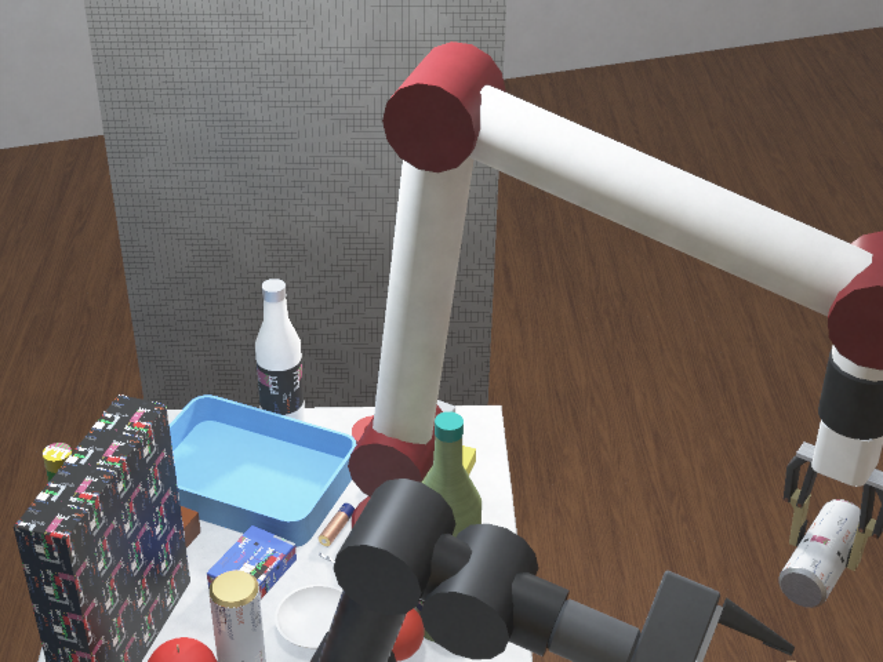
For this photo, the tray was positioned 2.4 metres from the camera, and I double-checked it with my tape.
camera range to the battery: 2.26 metres.
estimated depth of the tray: 2.4 metres.
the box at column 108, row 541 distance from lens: 1.85 metres.
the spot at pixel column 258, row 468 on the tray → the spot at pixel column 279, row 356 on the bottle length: 0.21 metres.
